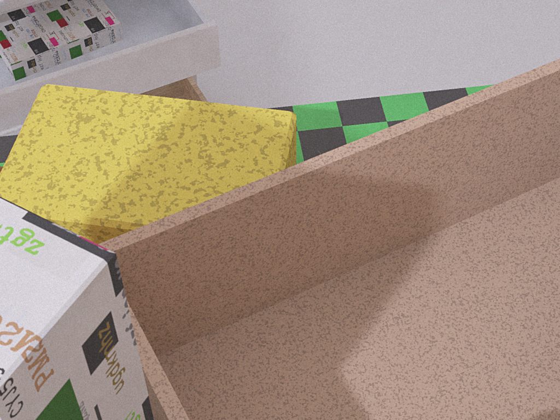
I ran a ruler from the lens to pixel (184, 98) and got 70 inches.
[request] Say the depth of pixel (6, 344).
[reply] 8 inches
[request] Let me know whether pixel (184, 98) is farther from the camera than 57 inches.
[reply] Yes
